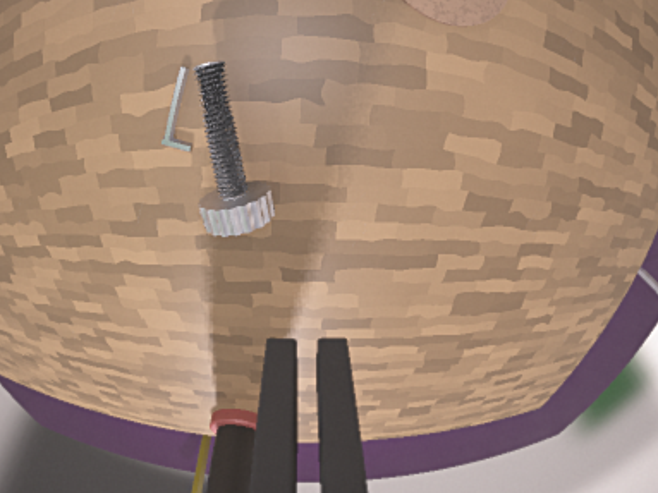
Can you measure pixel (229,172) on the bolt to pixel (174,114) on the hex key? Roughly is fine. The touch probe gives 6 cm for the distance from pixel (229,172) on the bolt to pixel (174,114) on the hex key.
6 cm

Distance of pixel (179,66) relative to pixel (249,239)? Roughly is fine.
14 cm

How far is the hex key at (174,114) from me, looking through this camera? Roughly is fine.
17 cm

